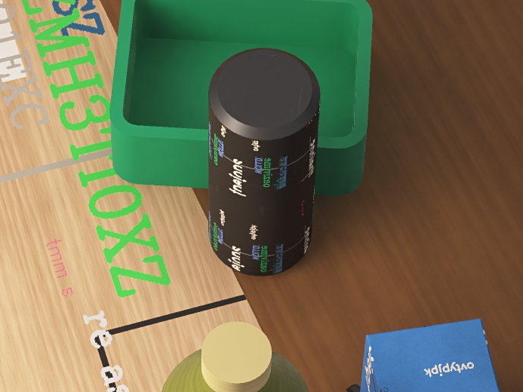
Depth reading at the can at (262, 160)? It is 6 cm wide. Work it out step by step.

Actual size = 6.0 cm (from the question)
Endpoints: (208, 162), (315, 162)
Apparent size = 315 − 208 = 107 px
Focal length ≈ 2600 px
Distance = focal length × actual size / apparent size = 2600 × 6.0 / 107 = 145.8 cm
